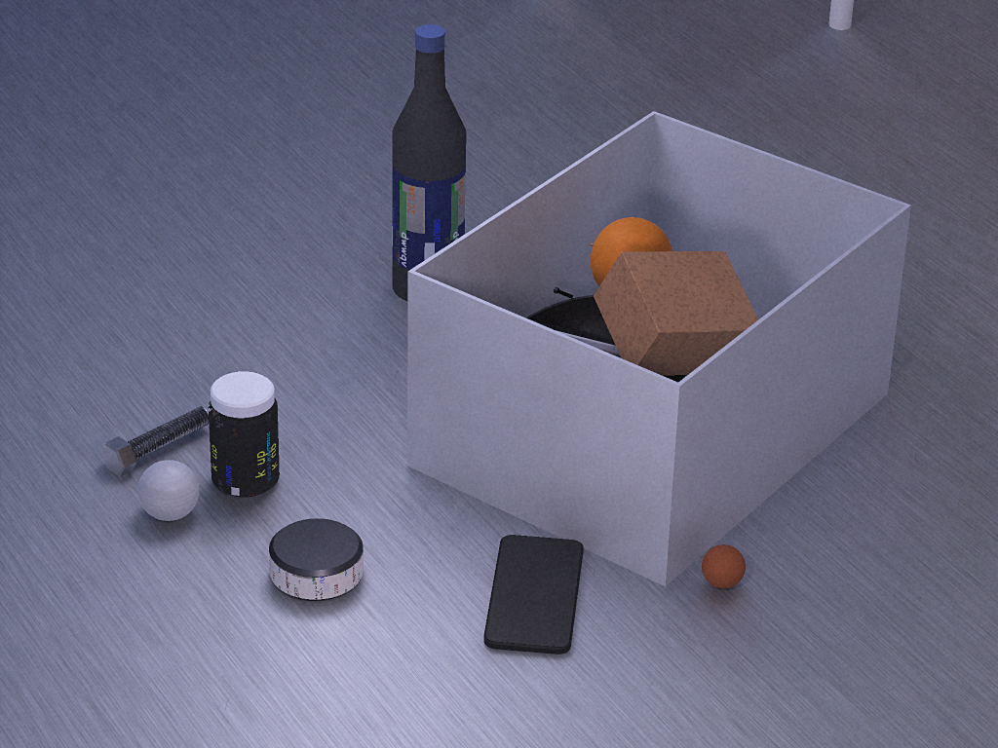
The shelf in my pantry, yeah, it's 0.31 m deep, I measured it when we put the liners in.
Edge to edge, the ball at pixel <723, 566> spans 0.04 m.
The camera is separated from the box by 2.46 m.
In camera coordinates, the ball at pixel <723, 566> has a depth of 2.43 m.
